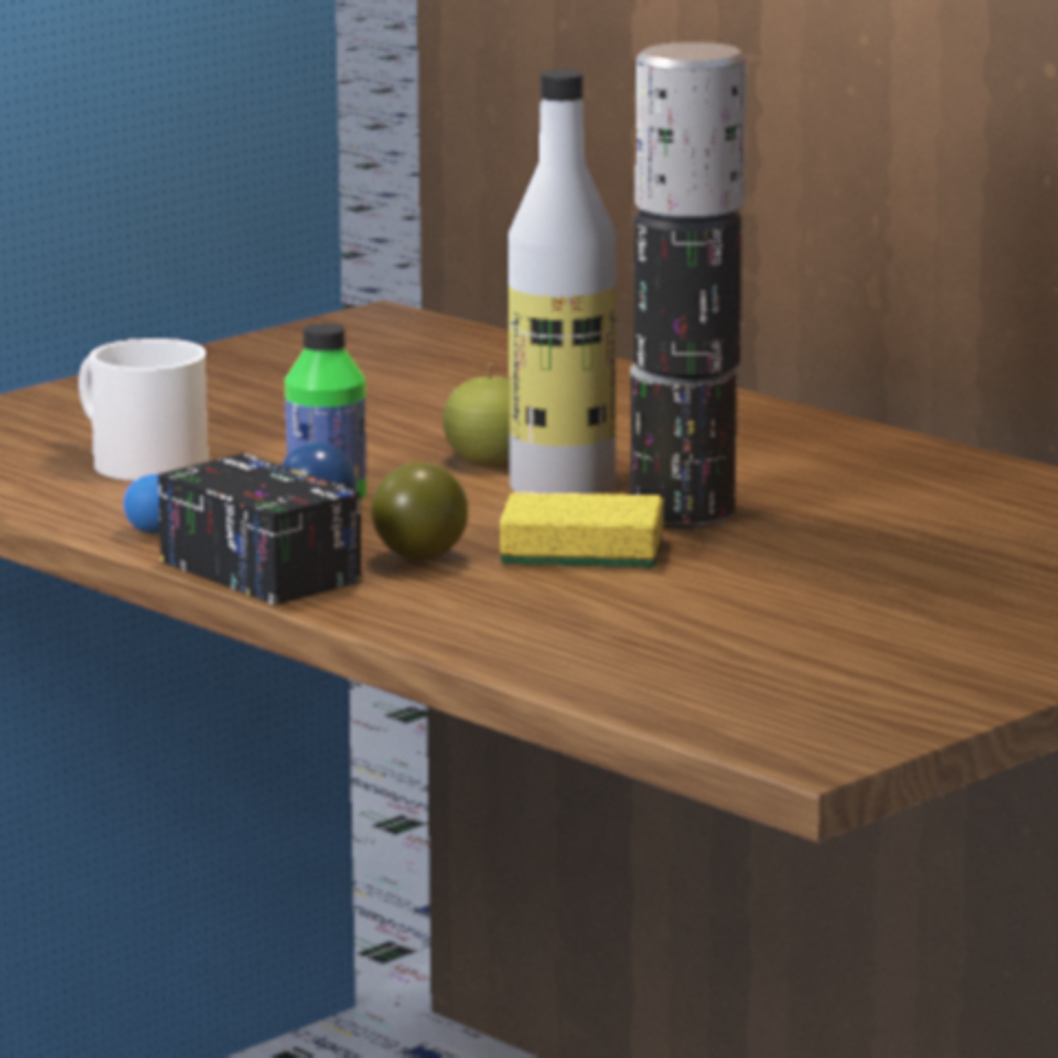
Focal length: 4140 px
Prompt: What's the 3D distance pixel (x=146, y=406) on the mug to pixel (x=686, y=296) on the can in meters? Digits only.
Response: 0.42

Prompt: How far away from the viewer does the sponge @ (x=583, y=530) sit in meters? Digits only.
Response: 2.8

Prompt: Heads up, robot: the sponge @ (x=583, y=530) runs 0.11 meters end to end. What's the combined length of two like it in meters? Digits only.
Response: 0.22

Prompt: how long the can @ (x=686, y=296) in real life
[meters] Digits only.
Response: 0.11

